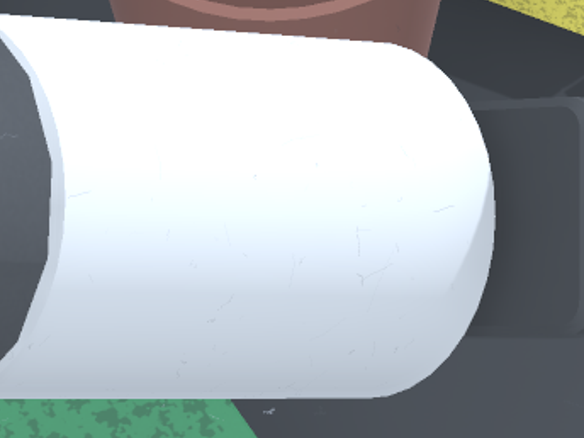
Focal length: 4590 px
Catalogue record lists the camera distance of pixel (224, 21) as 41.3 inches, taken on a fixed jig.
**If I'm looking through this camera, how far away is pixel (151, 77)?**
Around 26.1 inches.

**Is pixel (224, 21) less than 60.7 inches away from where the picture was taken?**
Yes.

